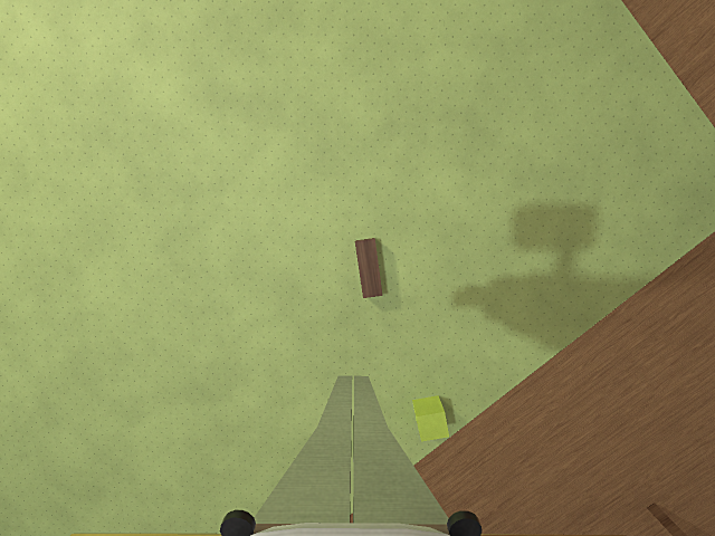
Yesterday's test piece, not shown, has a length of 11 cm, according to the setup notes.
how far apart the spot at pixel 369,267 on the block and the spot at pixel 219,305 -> about 16.6 cm
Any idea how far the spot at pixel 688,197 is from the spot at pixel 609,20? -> about 18.1 cm
